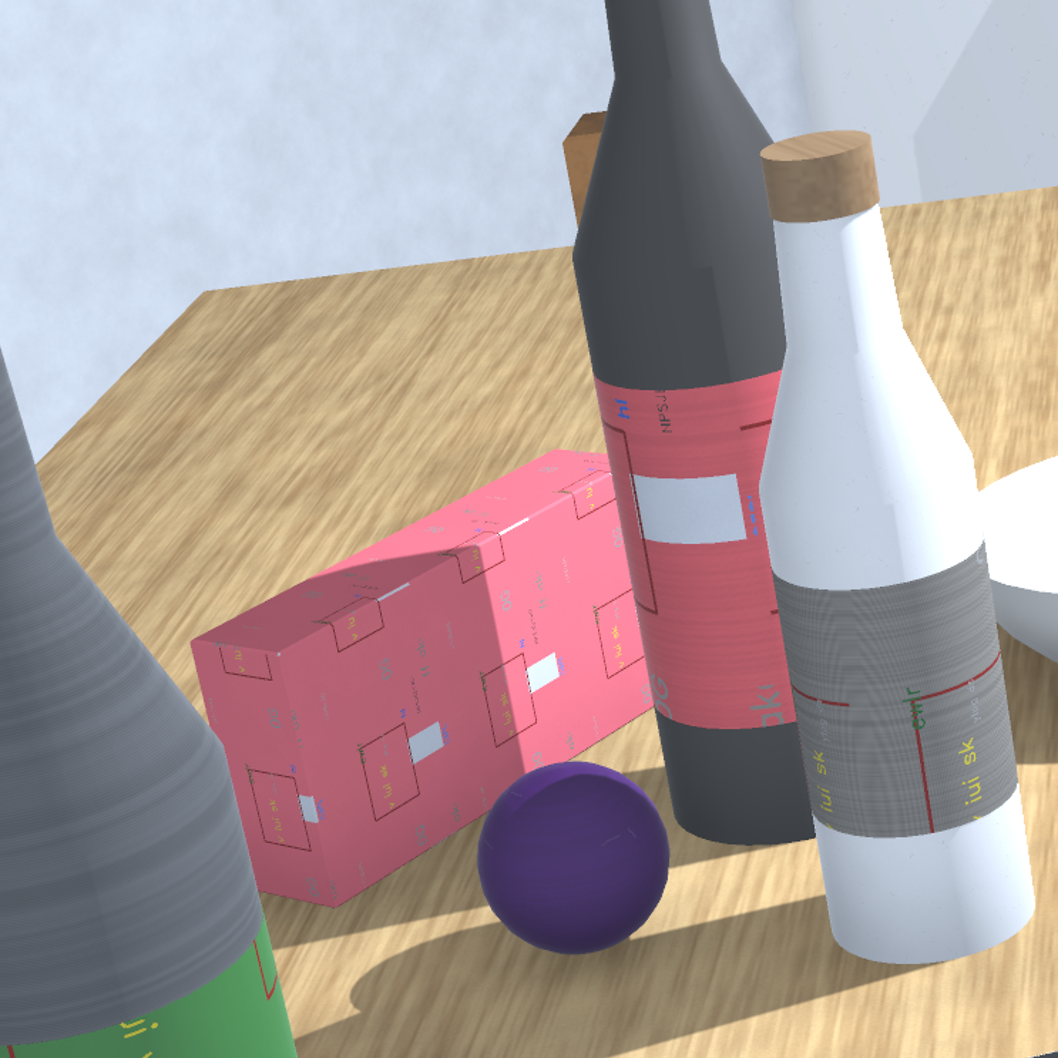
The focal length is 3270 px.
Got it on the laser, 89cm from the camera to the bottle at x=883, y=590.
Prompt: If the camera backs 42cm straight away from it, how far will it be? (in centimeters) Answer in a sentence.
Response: It works out to 131cm.

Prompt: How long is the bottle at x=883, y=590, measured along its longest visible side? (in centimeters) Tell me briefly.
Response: 23.6cm end to end.

